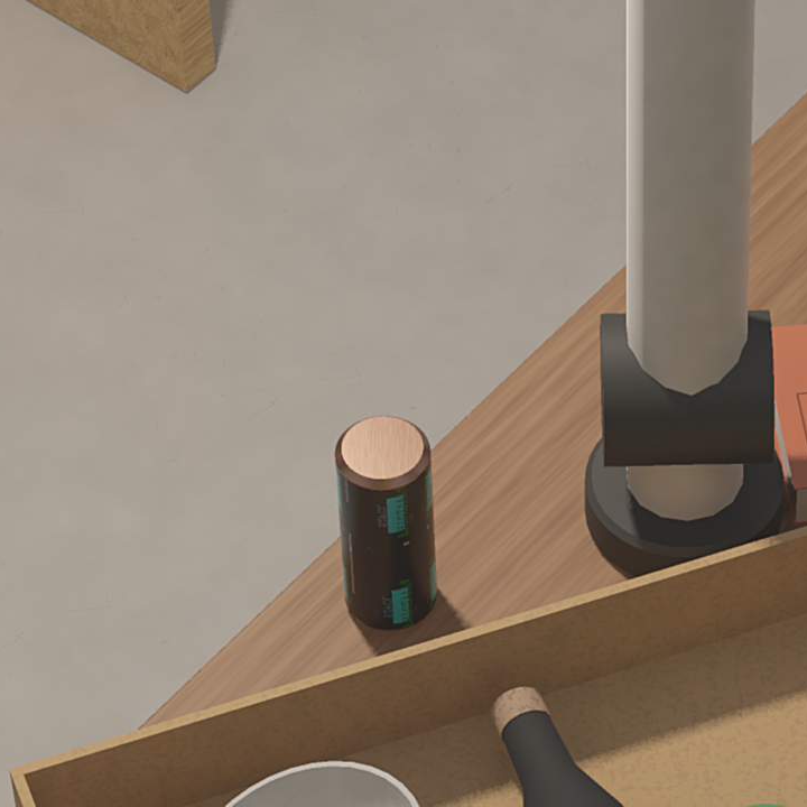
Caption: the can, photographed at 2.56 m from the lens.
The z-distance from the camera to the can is 2.56 m.
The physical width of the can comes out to 0.05 m.
